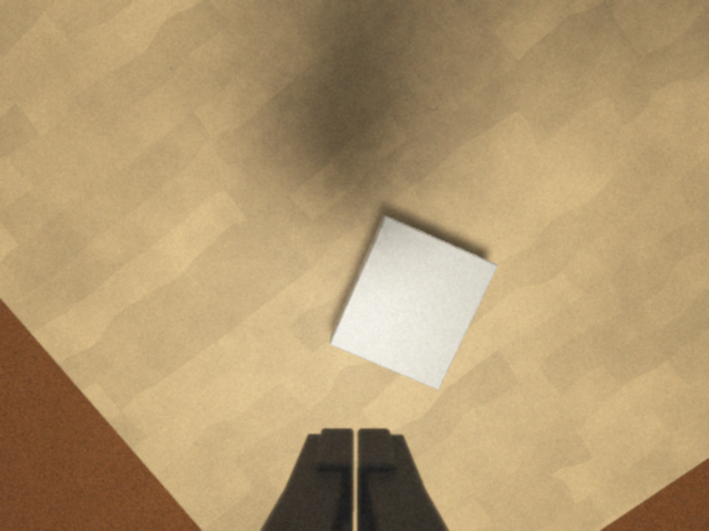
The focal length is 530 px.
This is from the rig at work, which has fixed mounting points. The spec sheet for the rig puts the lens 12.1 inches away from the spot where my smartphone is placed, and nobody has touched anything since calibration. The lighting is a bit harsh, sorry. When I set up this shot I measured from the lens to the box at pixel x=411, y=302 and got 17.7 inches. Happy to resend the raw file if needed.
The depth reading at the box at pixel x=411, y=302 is 17.7 inches.
